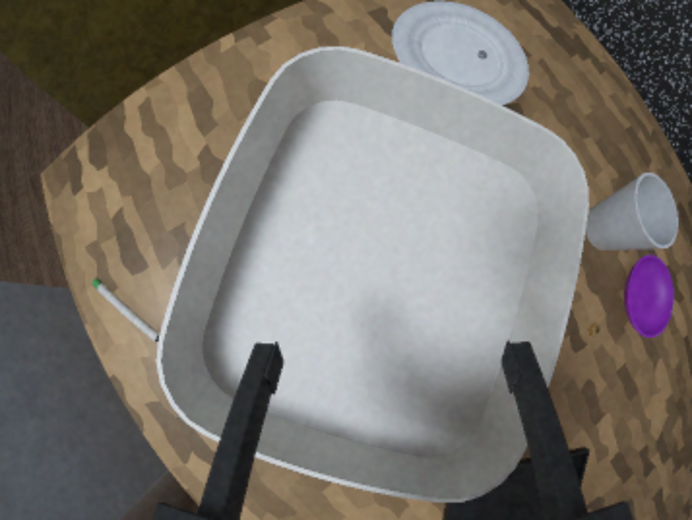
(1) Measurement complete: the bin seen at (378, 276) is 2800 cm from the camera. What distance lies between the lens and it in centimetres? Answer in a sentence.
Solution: It looks closer to 26.8 cm, so I'd double-check that 2800 cm.
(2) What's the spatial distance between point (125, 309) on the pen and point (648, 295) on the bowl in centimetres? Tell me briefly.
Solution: Straight line: 53.5 cm.
